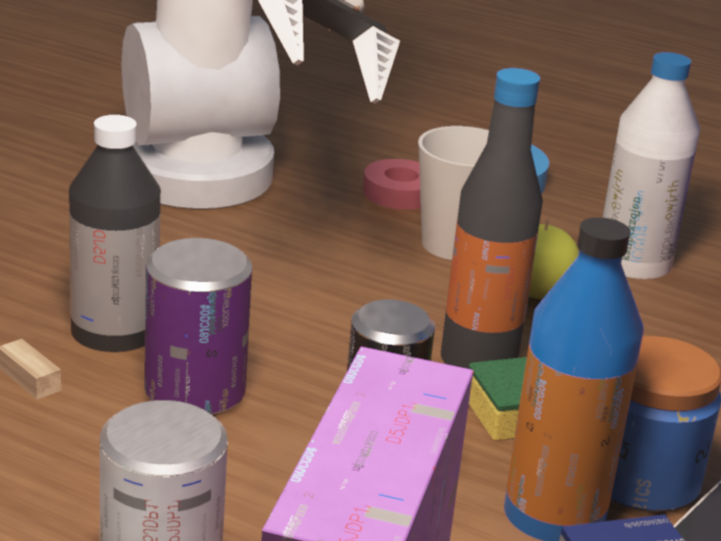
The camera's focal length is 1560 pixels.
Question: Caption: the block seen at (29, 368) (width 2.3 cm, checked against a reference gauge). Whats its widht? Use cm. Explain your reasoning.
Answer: Real span ≈ 2.3 cm (as stated)
No estimate is needed, so the answer is 2.3 cm.
